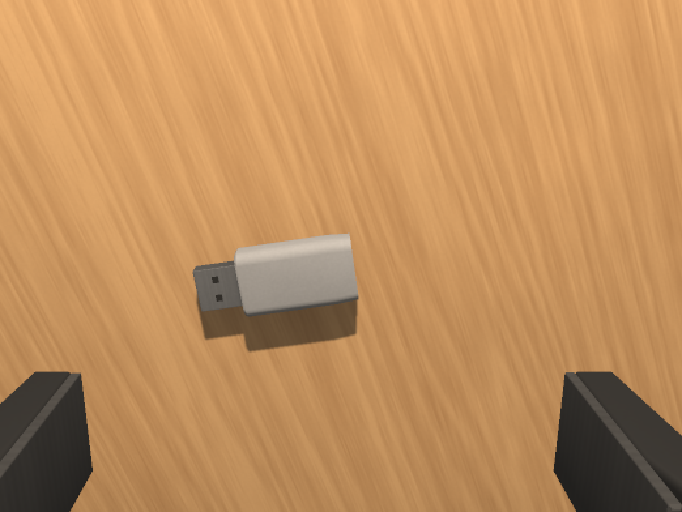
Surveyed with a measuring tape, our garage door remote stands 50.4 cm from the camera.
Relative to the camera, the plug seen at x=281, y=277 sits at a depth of 16.4 cm.
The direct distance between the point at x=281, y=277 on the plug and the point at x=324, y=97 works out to 4.9 cm.
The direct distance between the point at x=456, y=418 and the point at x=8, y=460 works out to 13.7 cm.
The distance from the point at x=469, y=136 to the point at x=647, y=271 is 6.5 cm.
